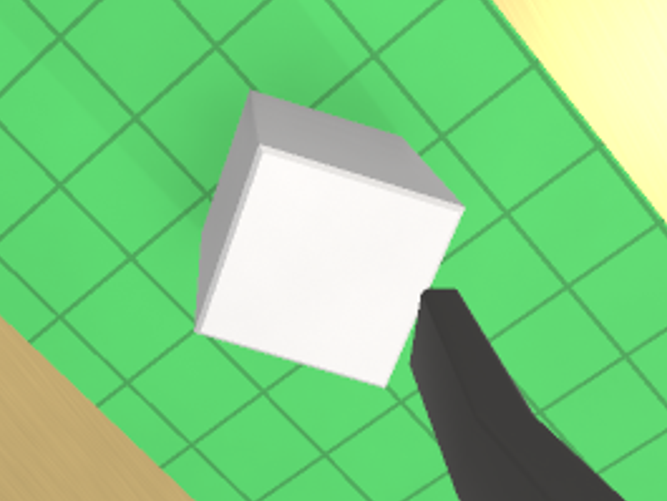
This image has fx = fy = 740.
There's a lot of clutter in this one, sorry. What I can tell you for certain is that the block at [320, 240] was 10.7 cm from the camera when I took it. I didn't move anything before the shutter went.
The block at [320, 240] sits 10.7 cm from the camera.
